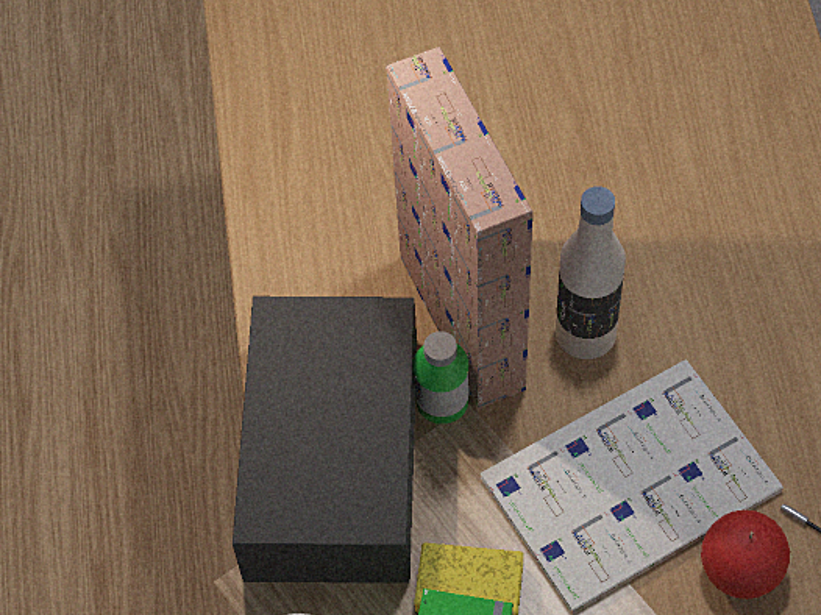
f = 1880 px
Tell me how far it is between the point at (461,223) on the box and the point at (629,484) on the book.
1.1 feet

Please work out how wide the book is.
0.5 feet

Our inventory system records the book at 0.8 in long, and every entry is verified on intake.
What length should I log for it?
About 0.8 feet, going by the photo. Is 0.8 in a typo?

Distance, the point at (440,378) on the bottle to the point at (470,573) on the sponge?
0.6 feet

